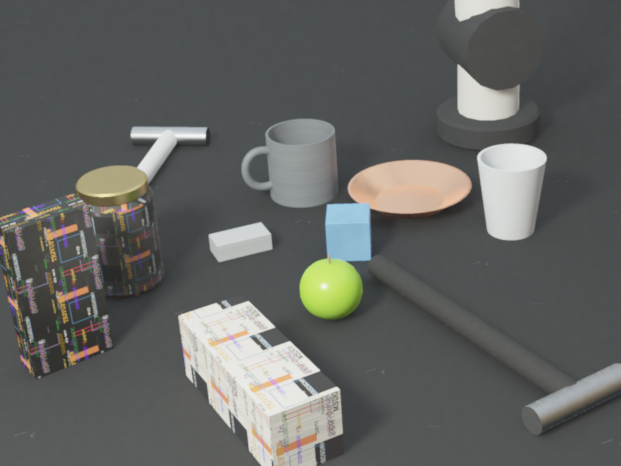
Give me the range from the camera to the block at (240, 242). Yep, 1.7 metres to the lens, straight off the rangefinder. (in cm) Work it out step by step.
Depth ≈ 170.0 cm (from the question)
There's nothing to calculate: the depth is 170.0 cm.
